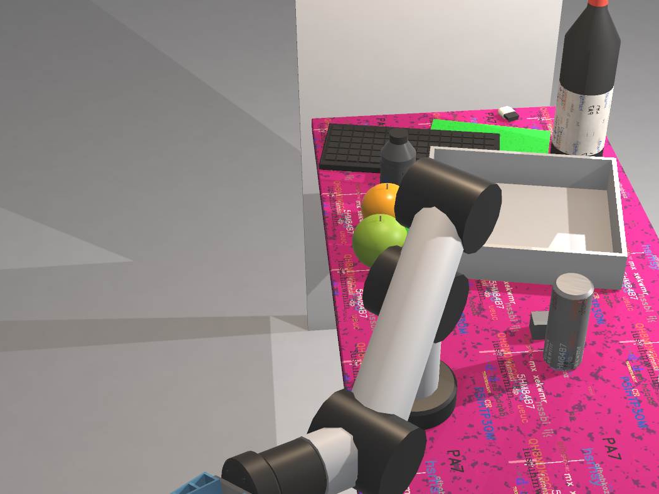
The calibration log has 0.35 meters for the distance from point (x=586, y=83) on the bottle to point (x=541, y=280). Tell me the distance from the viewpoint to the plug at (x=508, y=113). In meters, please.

2.02 meters

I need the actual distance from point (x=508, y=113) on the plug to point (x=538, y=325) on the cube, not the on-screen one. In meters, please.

0.59 meters

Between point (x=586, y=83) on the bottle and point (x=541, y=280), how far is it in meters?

0.35 meters

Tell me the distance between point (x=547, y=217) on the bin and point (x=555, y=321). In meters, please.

0.35 meters

